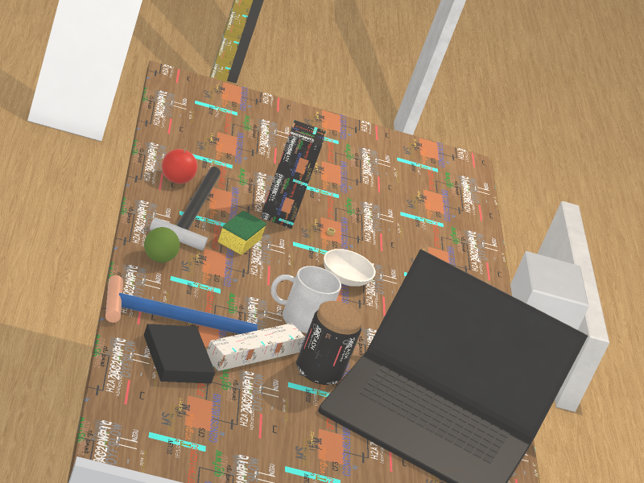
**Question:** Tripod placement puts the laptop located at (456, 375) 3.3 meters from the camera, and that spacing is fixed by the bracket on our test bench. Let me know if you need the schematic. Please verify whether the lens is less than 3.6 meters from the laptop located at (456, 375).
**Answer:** yes

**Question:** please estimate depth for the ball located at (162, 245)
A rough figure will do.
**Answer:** 3.3 meters

